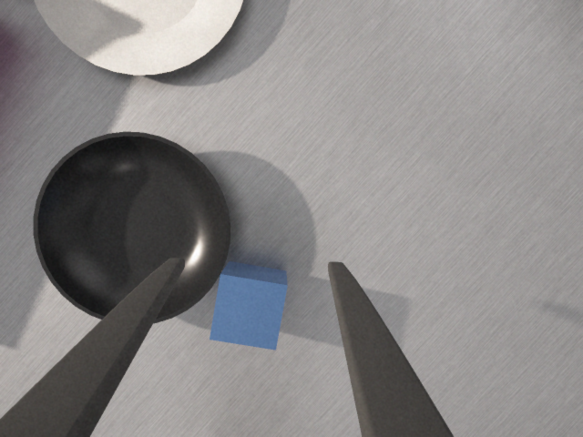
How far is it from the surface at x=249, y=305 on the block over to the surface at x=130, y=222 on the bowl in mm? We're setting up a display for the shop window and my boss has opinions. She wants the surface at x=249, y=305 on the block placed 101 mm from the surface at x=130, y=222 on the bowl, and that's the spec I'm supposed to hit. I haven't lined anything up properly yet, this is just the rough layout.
Roughly 114 mm in a straight line.

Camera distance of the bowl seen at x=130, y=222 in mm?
Close to 288 mm.

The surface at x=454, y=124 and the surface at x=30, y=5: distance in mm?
About 329 mm, straight-line.

